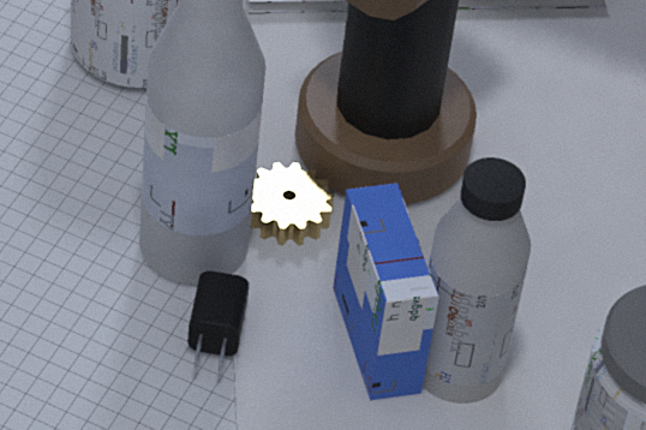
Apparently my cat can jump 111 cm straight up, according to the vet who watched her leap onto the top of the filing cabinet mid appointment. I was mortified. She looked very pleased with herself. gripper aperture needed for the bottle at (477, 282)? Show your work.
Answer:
Depth: about 118.5 cm
Edges: (430, 271), (521, 289)
Apparent span = sqrt((521 - 430)^2 + (289 - 271)^2) = 93 px
Focal length: about 2390 px
Physical span = depth * apparent span / focal length = 118.5 * 93 / 2390 = 4.6 cm
